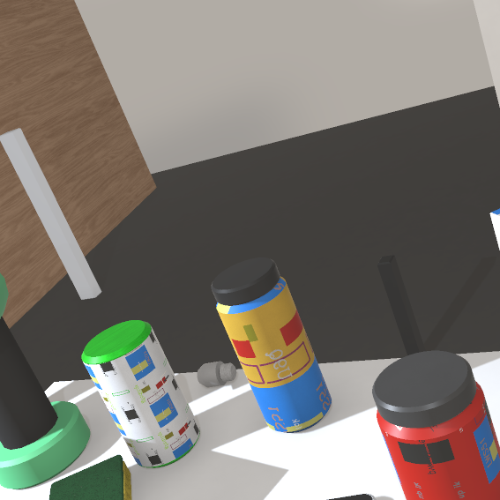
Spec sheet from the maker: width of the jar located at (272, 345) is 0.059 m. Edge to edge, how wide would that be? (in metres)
0.059 m
